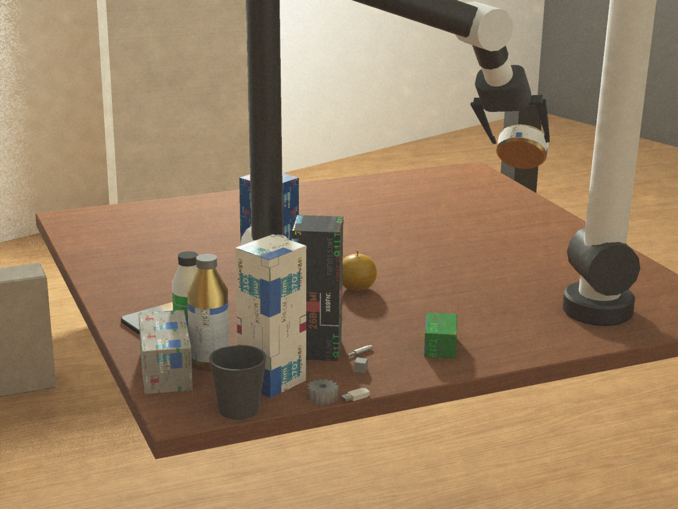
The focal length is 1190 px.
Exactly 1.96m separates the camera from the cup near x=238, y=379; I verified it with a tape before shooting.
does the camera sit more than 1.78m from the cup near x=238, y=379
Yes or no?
yes
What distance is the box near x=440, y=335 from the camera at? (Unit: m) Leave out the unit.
2.21
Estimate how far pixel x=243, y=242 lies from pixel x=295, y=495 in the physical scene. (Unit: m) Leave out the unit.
1.21
